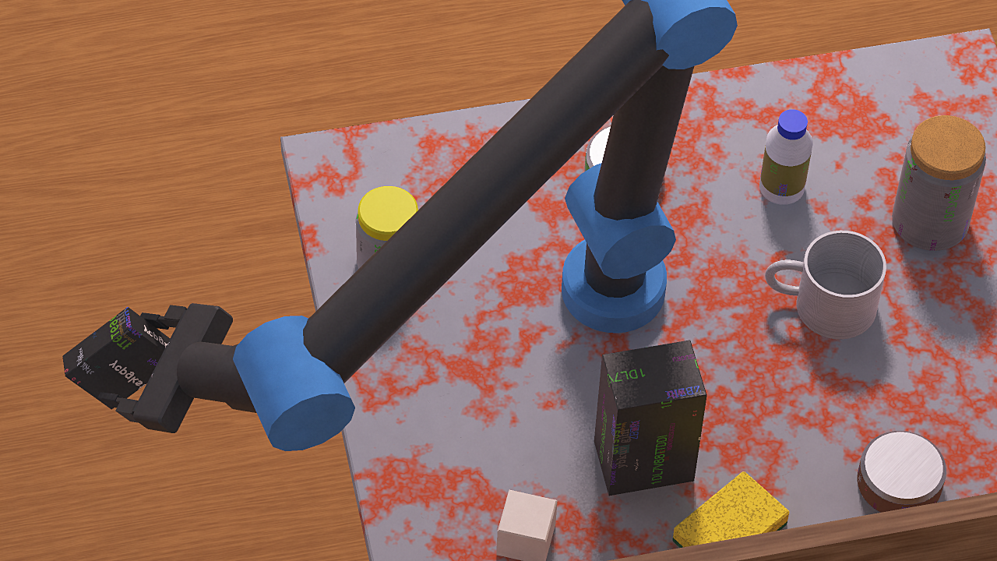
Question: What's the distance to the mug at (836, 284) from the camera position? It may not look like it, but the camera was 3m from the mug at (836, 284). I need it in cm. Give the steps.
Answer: Depth ~ 300.0 cm, as given
Answer: 300.0 cm
